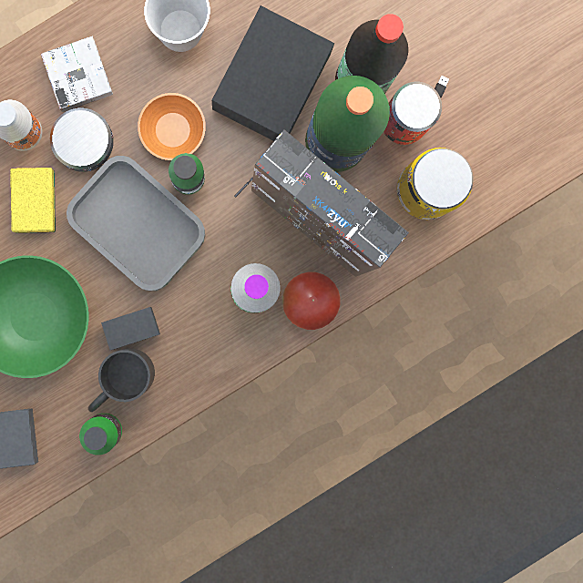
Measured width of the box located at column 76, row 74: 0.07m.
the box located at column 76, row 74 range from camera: 1.55m
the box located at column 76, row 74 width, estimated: 0.07m
